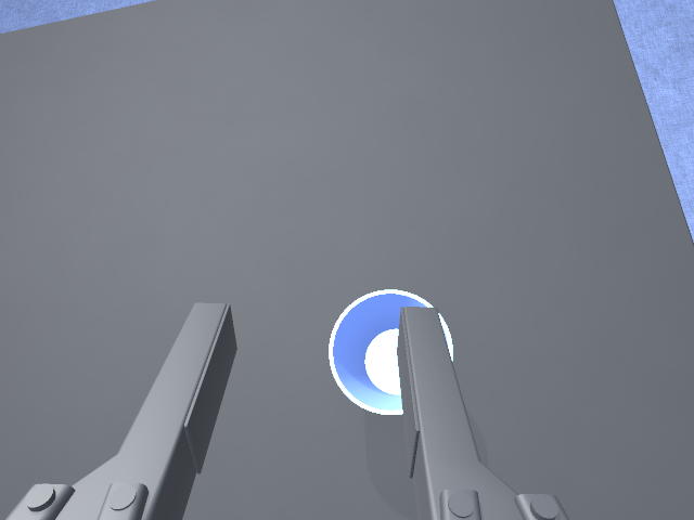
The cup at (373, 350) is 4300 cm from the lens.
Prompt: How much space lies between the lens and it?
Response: I think there's been a mix-up: it looks like 41.7 cm, not 4300 cm.

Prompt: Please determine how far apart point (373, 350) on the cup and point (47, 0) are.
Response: 179.9 cm.

